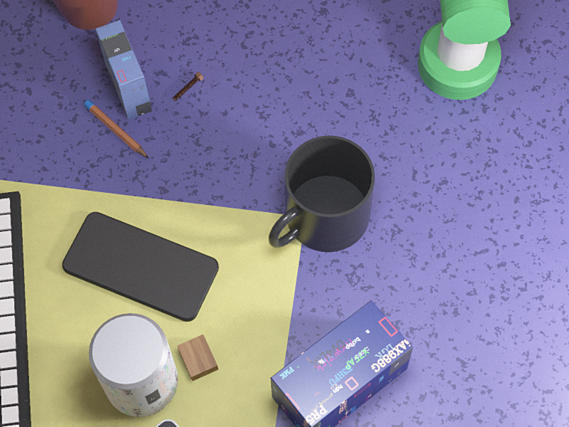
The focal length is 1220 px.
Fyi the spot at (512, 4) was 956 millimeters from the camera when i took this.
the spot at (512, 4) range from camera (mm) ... 956
